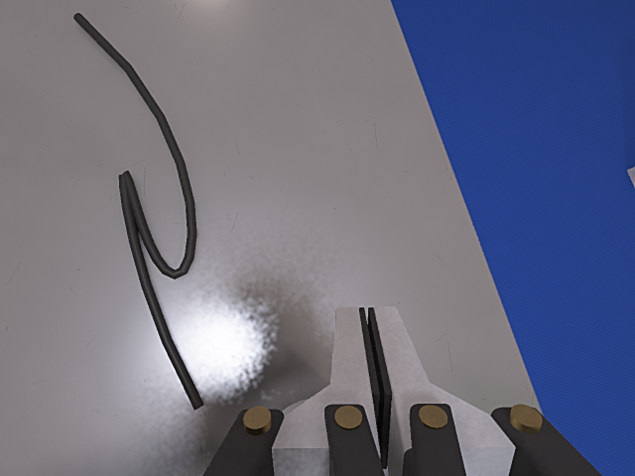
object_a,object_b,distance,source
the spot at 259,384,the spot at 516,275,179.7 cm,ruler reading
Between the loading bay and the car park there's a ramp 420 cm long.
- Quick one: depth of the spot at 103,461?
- 26.8 cm.
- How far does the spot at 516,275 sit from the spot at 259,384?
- 179.7 cm.
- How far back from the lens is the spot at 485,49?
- 206.1 cm.
